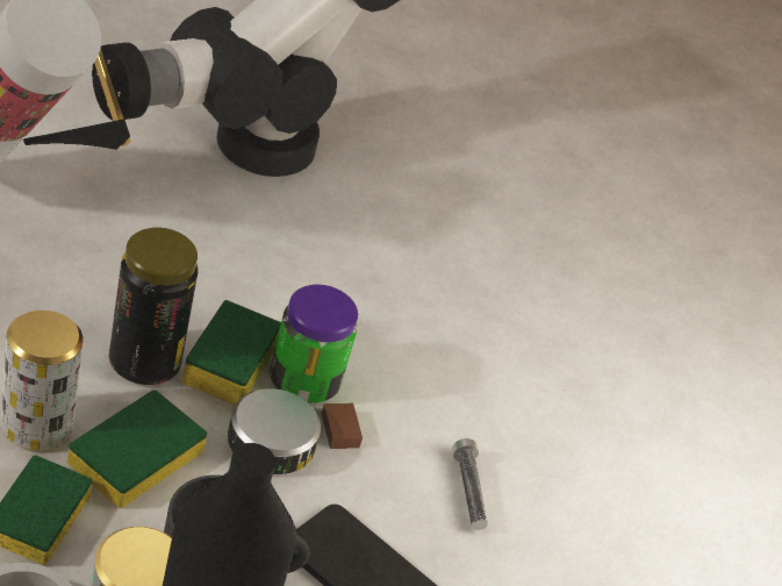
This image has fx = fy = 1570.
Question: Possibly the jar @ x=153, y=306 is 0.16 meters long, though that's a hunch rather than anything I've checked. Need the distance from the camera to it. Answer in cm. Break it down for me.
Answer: Actual size: about 15.4 cm
Edge pixels: (143, 384), (164, 229)
Apparent size = sqrt((164 - 143)^2 + (384 - 229)^2) = 156 px
Depth = focal length * actual size / apparent size = 1570 * 15.4 / 156 = 155.0 cm
